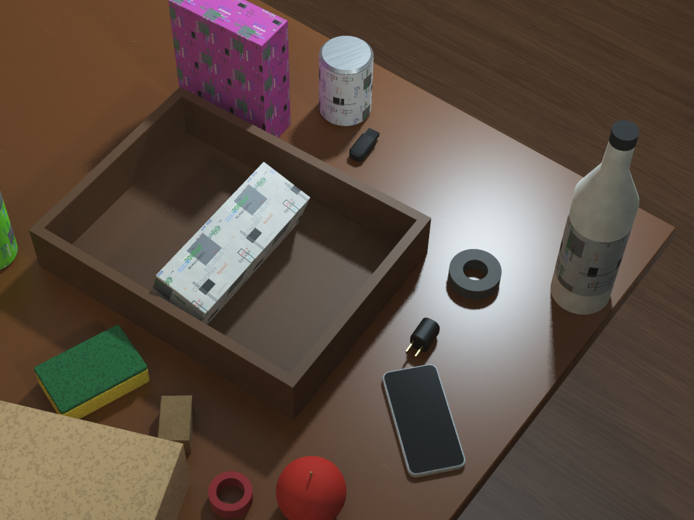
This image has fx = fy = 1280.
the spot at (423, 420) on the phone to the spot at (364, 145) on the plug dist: 0.43 metres
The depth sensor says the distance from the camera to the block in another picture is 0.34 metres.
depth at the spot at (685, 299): 2.66 metres
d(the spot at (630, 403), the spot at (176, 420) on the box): 1.29 metres
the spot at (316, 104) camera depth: 1.82 metres
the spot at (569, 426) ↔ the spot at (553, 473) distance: 0.11 metres
